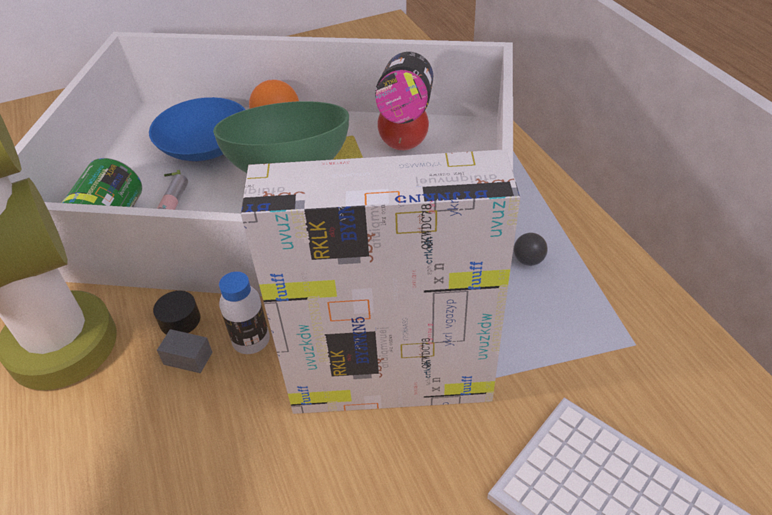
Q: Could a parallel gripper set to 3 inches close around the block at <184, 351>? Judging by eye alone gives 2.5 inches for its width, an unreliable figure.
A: yes
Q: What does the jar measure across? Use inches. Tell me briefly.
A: Close to 2.5 inches.
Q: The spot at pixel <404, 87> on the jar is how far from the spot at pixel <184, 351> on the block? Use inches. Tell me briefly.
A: Approximately 15.3 inches.
